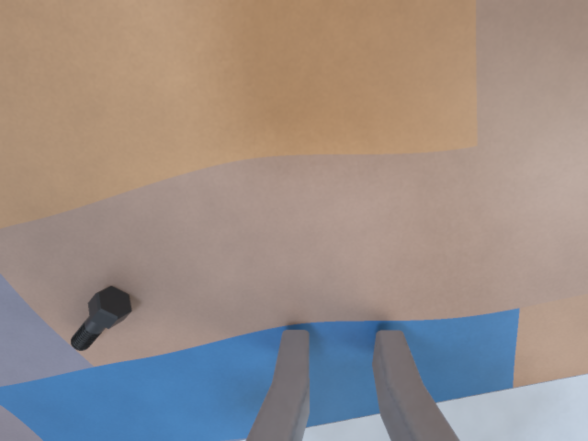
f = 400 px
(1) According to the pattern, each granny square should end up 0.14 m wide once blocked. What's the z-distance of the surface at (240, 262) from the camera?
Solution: 0.108 m
